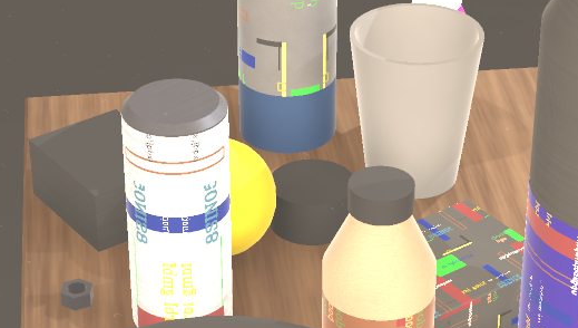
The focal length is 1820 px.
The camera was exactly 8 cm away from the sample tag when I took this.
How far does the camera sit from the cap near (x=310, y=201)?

101.6 cm or so.

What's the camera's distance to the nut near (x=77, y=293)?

It's roughly 97.2 cm from the lens.

